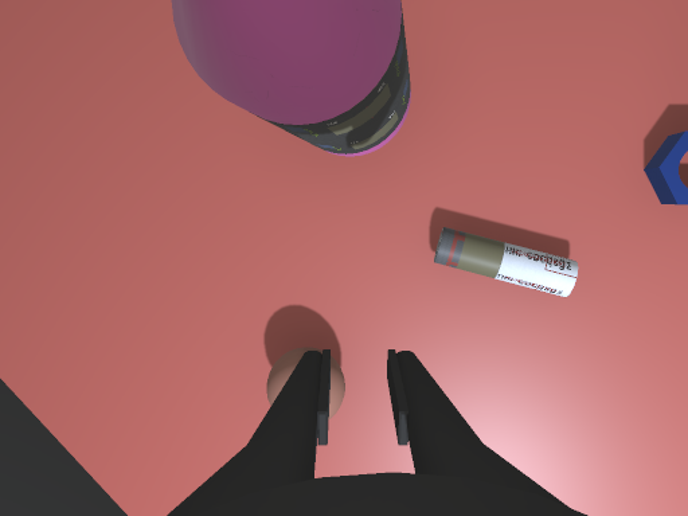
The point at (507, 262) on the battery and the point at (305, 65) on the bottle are 157mm apart.
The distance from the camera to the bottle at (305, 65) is 124mm.
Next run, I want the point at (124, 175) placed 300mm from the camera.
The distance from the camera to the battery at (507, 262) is 247mm.
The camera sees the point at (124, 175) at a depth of 290mm.
